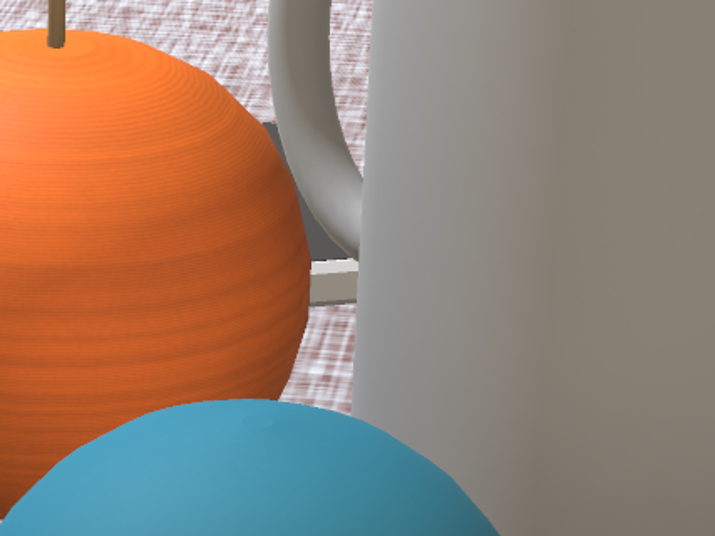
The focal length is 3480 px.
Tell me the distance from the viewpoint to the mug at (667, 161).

461 mm or so.

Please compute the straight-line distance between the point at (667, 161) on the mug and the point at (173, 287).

The distance is about 68 mm.

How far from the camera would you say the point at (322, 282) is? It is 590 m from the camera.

590 m can't be right. It looks like about 588 mm.

